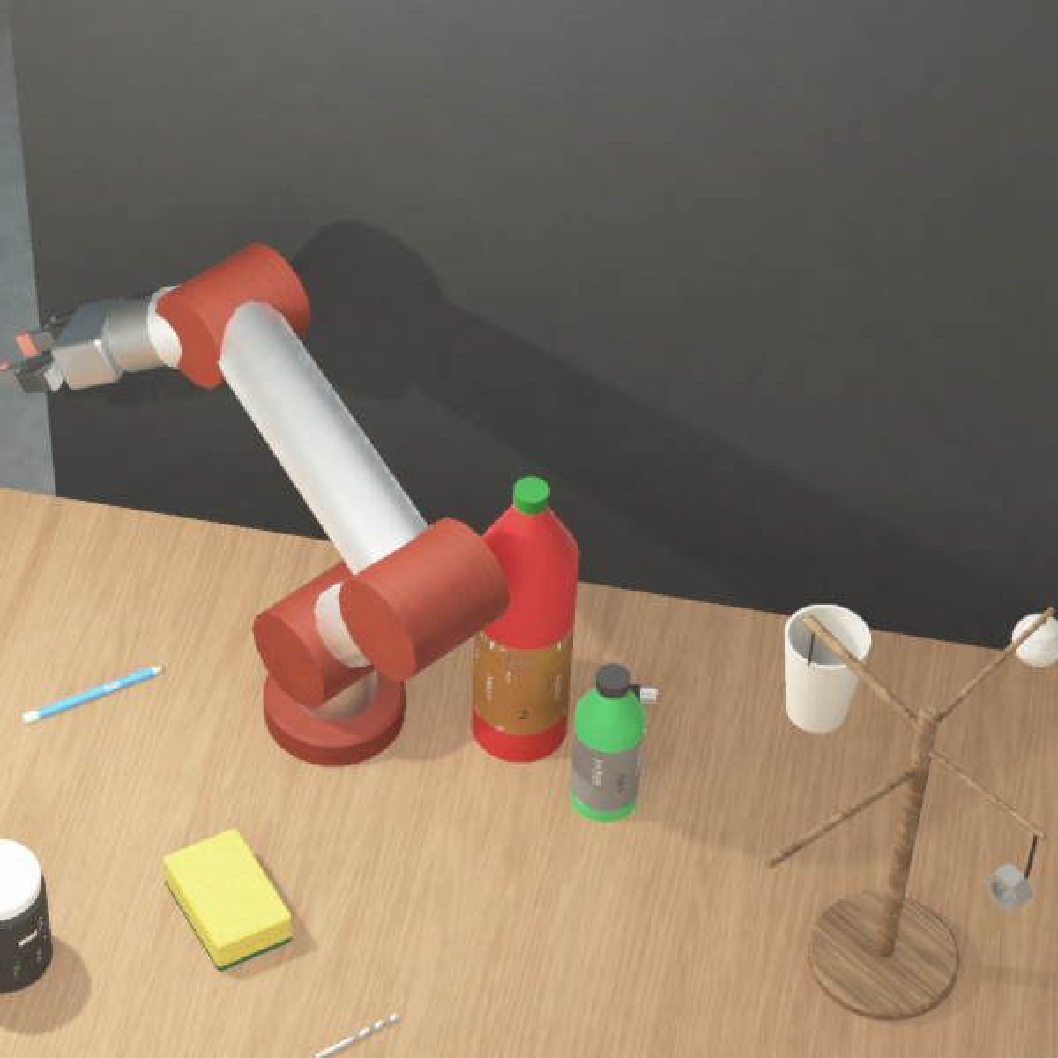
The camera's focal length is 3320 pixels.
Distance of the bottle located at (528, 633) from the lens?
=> 2.88 meters
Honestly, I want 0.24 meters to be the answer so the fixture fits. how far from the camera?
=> 2.88 meters
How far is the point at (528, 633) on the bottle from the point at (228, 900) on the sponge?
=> 0.35 meters
